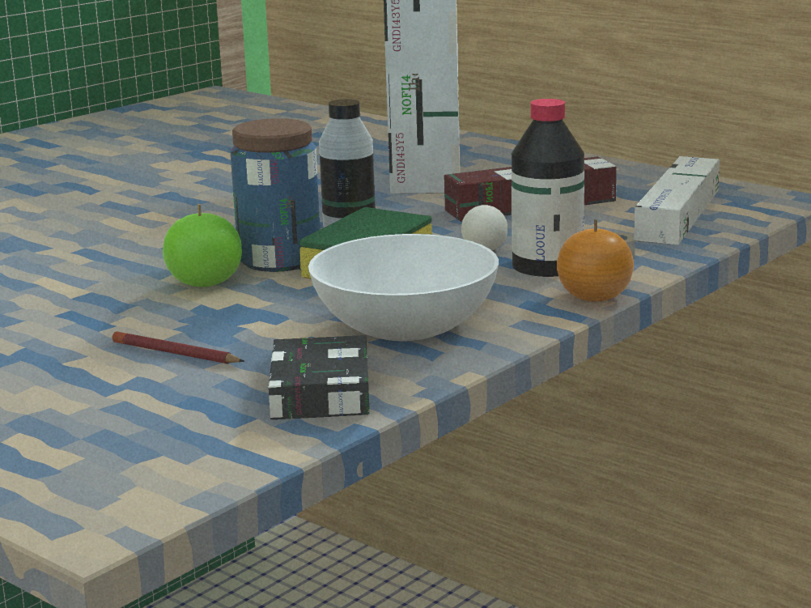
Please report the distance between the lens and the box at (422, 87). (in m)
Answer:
1.53
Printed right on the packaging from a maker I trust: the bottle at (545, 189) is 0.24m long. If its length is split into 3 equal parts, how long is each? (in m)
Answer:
0.08
